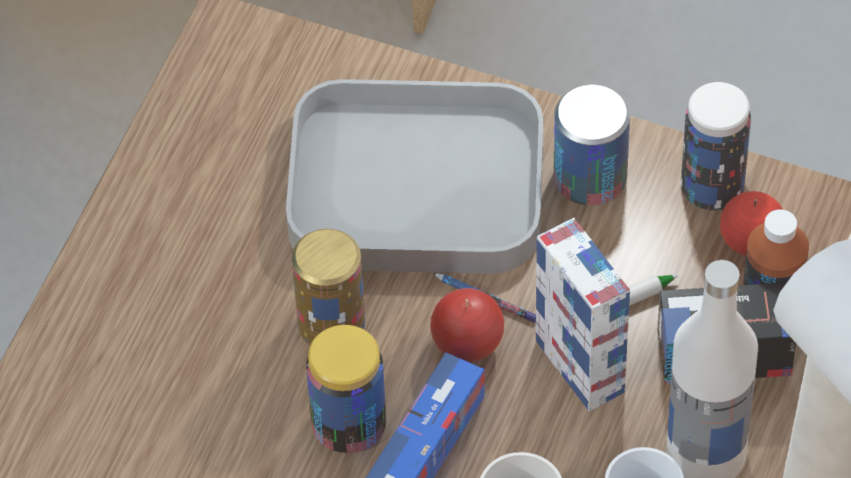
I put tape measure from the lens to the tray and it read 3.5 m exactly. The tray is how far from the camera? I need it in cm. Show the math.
Depth = 350.0 cm (as stated)
No estimate is needed, so the answer is 350.0 cm.
